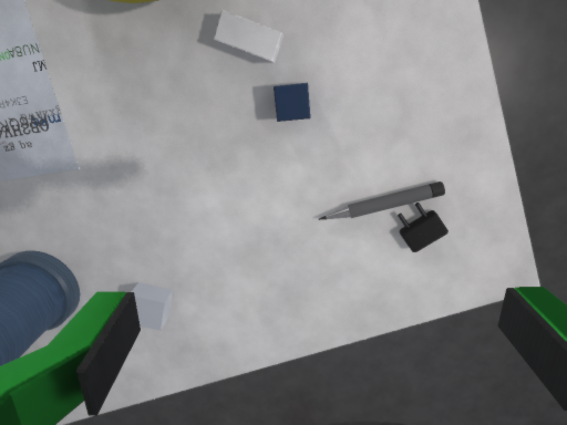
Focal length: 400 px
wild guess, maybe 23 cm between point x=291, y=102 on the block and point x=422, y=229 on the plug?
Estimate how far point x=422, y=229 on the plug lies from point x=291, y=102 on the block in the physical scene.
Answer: I'd say 17.2 cm.
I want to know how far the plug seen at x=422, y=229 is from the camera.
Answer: The camera is 38 cm from the plug seen at x=422, y=229.
